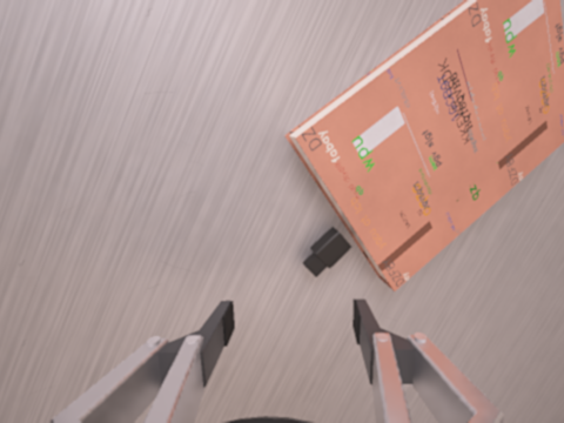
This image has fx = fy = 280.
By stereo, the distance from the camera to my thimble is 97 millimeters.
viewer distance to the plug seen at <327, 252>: 189 millimeters
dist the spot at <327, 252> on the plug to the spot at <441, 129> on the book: 110 millimeters
